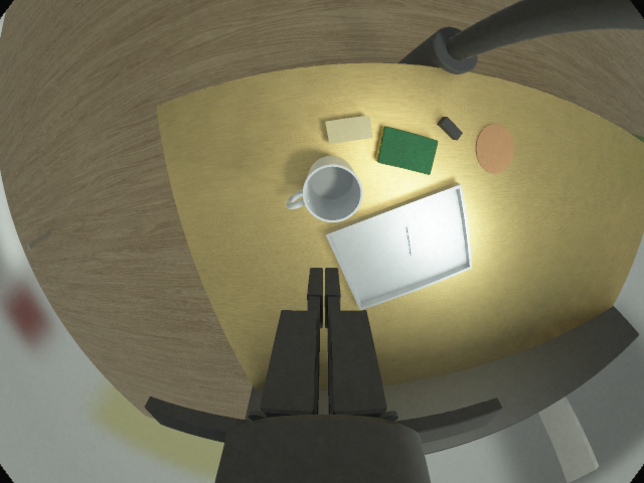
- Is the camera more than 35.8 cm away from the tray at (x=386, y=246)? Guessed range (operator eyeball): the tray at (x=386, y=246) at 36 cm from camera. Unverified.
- Yes.
